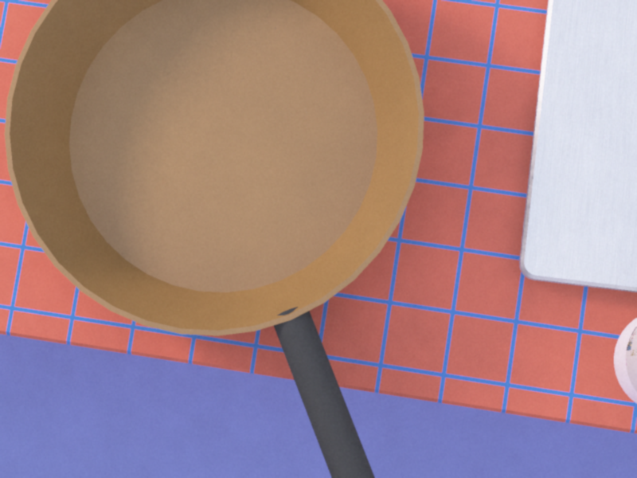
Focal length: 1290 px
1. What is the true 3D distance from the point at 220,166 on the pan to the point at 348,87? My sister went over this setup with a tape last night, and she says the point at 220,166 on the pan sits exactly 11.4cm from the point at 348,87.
11.4cm
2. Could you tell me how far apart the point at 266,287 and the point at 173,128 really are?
14.2cm
